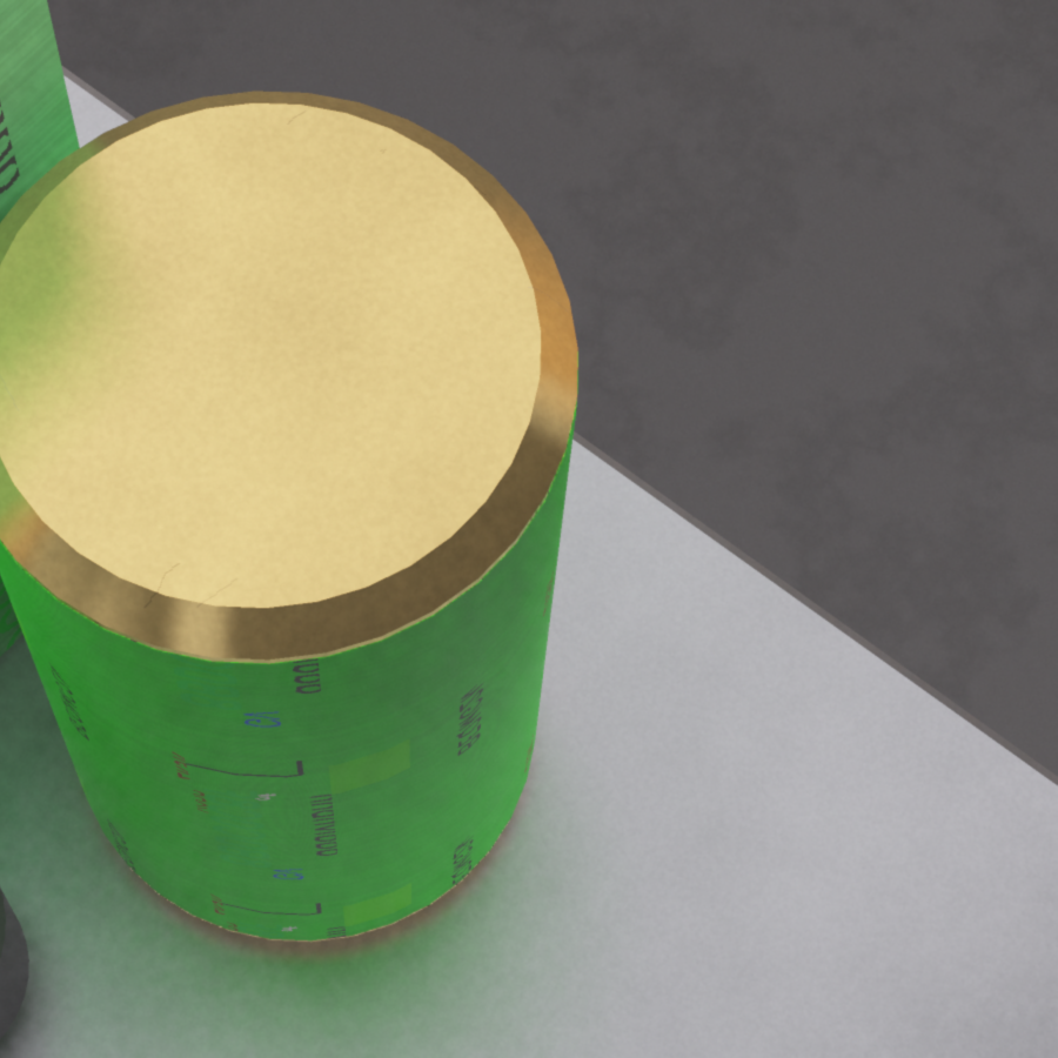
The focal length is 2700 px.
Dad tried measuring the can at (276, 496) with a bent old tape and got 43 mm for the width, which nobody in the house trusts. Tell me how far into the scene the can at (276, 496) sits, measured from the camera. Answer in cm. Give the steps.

Physical size ~ 6.6 cm
Edge pixels: (17, 615), (577, 400)
Apparent size = sqrt((577 - 17)**2 + (615 - 400)**2) = 600 px
Distance = focal length * physical size / apparent size = 2700 * 6.6 / 600 = 29.7 cm
